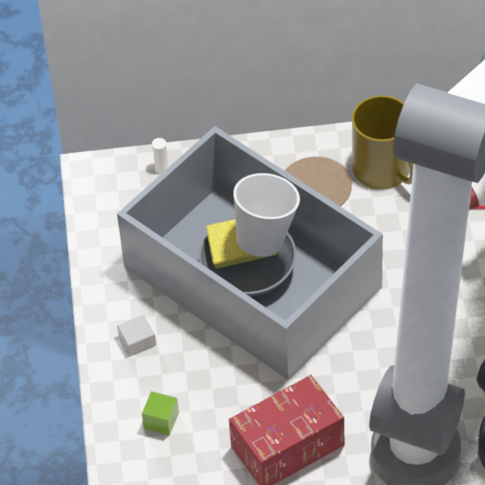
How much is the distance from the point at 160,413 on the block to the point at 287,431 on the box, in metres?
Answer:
0.18 m
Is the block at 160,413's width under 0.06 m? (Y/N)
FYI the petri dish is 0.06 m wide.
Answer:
Y
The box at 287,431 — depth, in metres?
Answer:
2.91 m
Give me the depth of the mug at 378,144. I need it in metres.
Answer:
3.16 m
